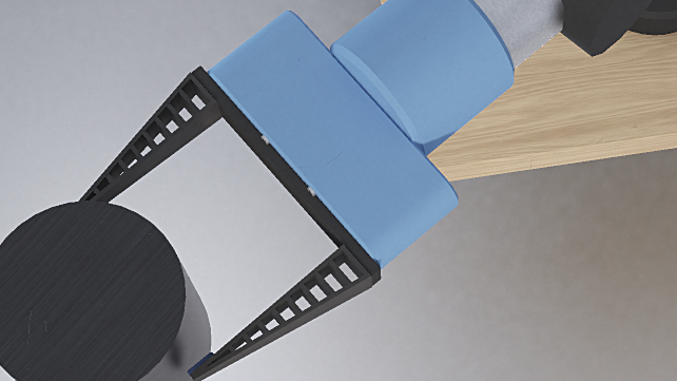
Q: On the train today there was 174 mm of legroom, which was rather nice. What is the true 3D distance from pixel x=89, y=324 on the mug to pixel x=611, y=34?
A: 297 mm
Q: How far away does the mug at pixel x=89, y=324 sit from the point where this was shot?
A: 684 mm
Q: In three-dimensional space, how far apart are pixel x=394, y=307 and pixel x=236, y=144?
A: 283 mm
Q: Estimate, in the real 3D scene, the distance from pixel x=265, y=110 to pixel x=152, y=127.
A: 56 mm
